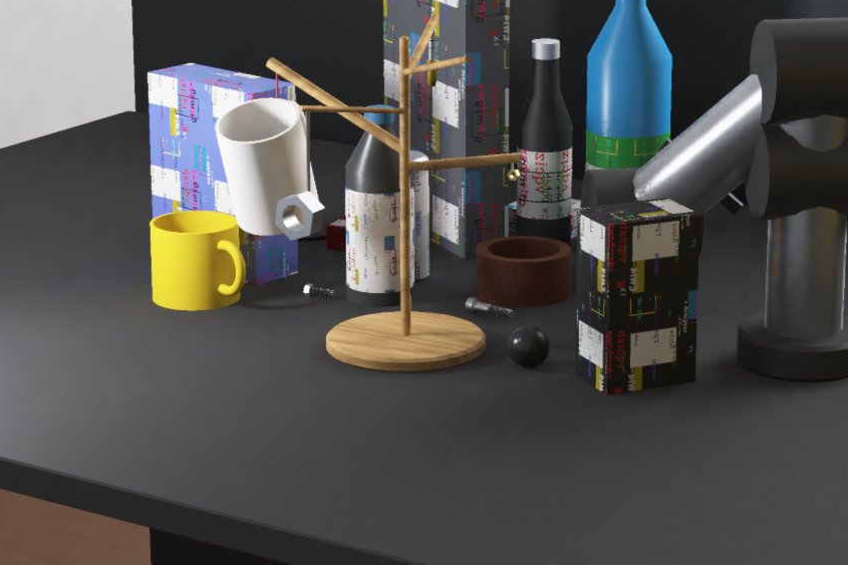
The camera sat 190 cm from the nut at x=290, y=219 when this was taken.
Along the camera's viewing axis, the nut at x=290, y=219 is 190 cm out.
